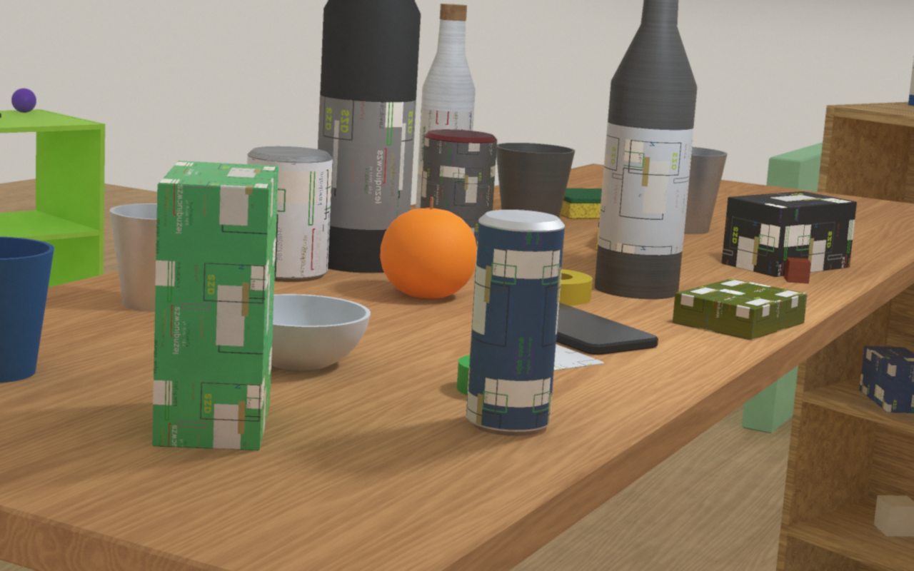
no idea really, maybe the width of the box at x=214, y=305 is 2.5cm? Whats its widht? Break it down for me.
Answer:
Distance from the camera ≈ 90.6 cm
Opposite edges: (155, 303), (273, 307)
Apparent size = √((273 - 155)² + (307 - 303)²) = 118 px
Focal length ≈ 1570 px
True size = distance from the camera × apparent size / focal length = 90.6 × 118 / 1570 = 6.8 cm
